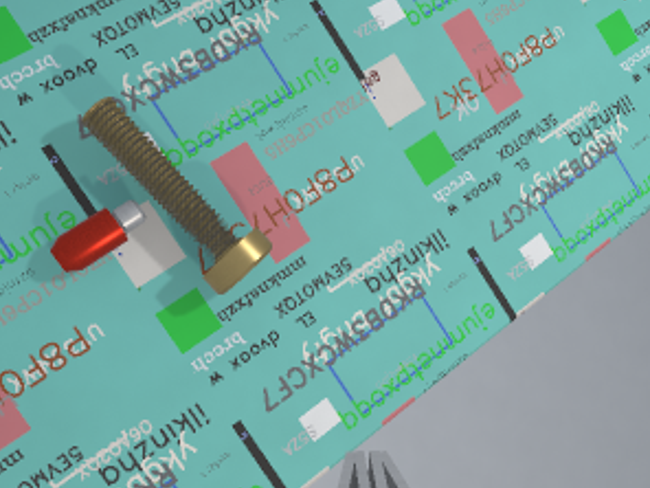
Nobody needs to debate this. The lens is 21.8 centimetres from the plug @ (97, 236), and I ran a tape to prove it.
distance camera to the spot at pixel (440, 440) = 86.8 centimetres
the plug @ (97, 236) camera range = 21.8 centimetres
